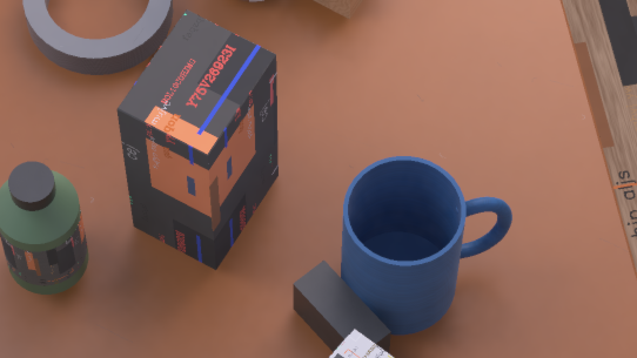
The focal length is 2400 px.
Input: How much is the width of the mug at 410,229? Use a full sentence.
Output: Edge to edge, the mug at 410,229 spans 0.1m.
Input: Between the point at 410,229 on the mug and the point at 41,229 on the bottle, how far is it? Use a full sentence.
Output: The 3D distance between the point at 41,229 on the bottle and the point at 410,229 on the mug comes to 0.26m.
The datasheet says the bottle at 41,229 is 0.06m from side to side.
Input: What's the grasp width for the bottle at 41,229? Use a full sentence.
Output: In reality, the bottle at 41,229 is 0.06m wide.
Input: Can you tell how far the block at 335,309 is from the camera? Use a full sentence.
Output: Measured from the camera, the block at 335,309 is 1.74m away.
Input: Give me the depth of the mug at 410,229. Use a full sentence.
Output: The depth of the mug at 410,229 is 1.8m.
